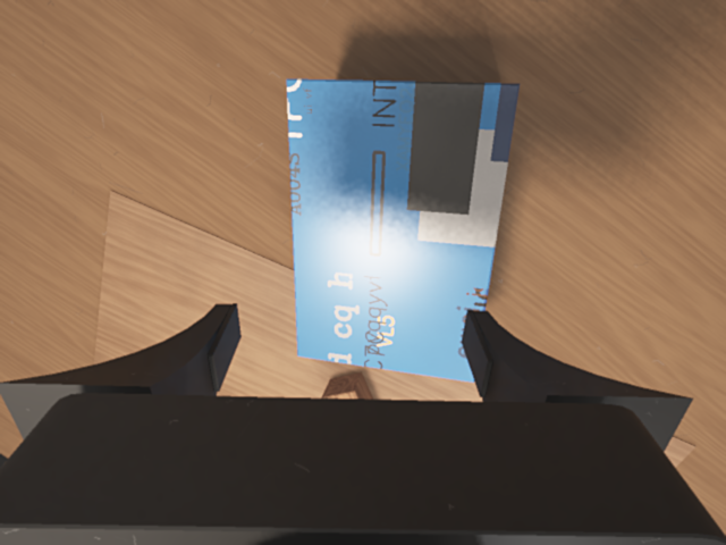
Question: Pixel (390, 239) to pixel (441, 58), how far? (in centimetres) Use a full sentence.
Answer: The segment joining pixel (390, 239) and pixel (441, 58) has a length of 11.8 centimetres.

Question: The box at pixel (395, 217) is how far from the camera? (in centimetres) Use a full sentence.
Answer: The distance from the camera to the box at pixel (395, 217) is 20.4 centimetres.

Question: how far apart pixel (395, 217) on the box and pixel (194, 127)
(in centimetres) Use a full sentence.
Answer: A straight line from pixel (395, 217) on the box to pixel (194, 127) would be 17.6 centimetres long.

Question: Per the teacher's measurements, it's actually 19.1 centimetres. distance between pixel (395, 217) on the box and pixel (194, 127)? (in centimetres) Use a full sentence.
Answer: Going straight from pixel (395, 217) on the box to pixel (194, 127) covers 19.1 centimetres.

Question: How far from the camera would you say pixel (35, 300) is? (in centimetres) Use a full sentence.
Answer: The distance from the camera to pixel (35, 300) is 42.2 centimetres.

